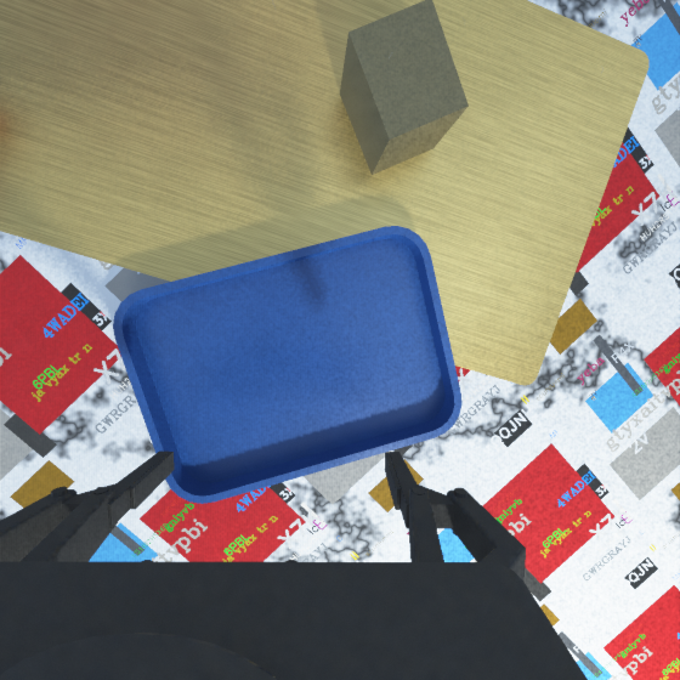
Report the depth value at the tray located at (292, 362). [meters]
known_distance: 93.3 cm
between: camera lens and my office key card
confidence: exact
0.229
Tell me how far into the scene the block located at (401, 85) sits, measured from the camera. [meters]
0.169
